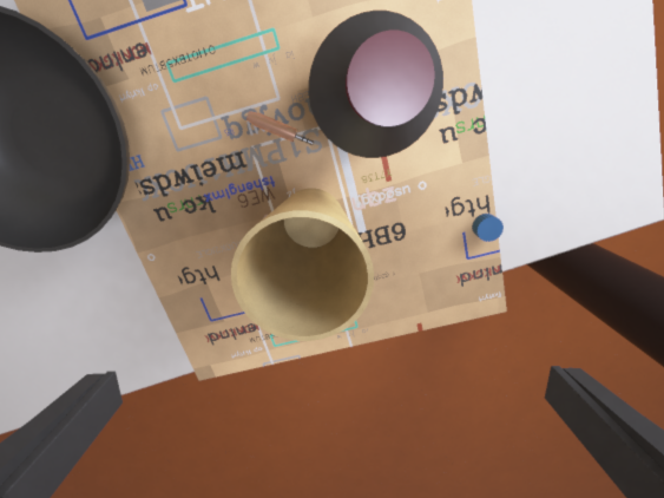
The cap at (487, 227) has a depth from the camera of 27.8 centimetres.
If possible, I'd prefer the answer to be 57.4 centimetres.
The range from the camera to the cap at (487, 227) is 27.8 centimetres.
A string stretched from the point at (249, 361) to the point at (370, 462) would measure 115.9 centimetres.
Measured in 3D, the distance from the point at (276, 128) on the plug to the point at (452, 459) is 138.6 centimetres.
